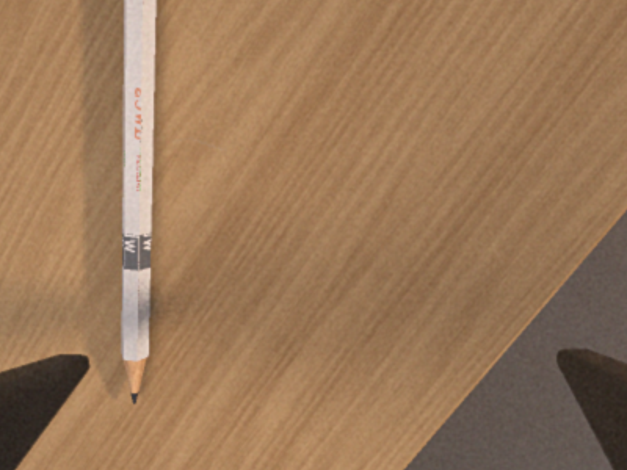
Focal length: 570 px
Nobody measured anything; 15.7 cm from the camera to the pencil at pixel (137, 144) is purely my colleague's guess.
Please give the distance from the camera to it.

Somewhere near 16.5 cm.

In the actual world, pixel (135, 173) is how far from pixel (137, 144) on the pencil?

That's roughly 0.8 cm.

